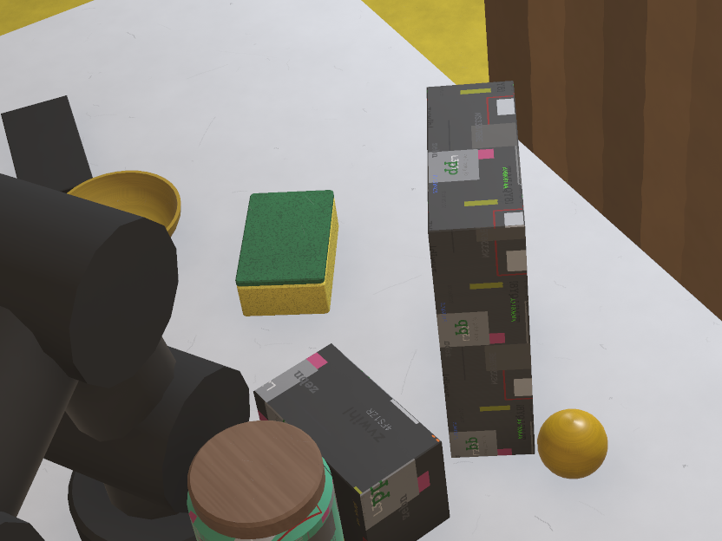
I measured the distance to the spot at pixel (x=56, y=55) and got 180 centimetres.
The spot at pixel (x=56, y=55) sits 180 centimetres from the camera.
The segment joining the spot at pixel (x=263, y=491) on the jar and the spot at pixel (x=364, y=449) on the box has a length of 12.6 centimetres.
